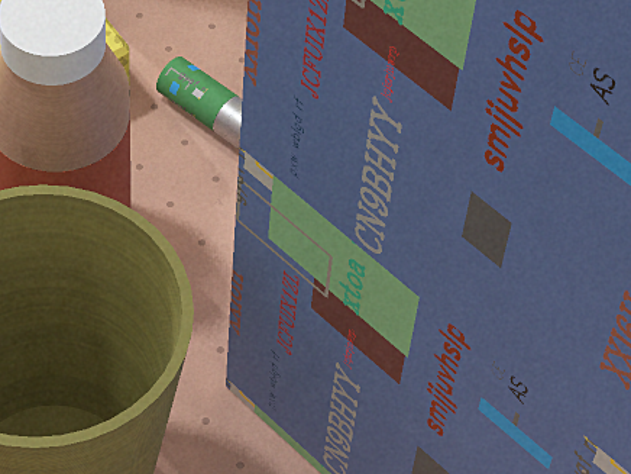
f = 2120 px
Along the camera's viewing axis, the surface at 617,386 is 484 mm out.
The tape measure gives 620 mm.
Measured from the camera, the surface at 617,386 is 620 mm away.
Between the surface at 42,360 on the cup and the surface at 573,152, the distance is 294 mm.
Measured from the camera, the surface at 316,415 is 785 mm away.
